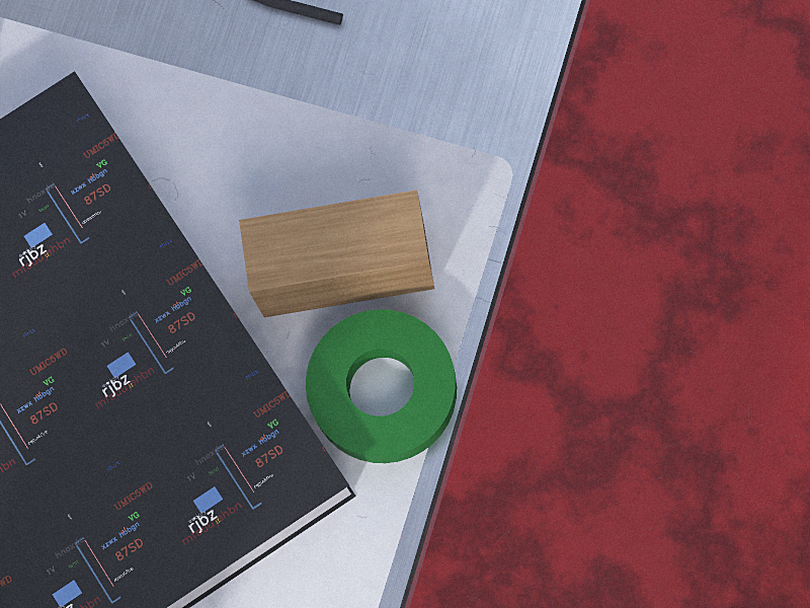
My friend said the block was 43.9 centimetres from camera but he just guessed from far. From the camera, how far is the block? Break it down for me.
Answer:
Physical span ≈ 8.3 cm
Endpoints: (246, 269), (425, 239)
Span in pixels = √((425 − 246)² + (269 − 239)²) = 181 px
Focal length ≈ 1980 px
Depth = focal length × physical span ÷ span in pixels = 1980 × 8.3 ÷ 181 = 90.8 cm
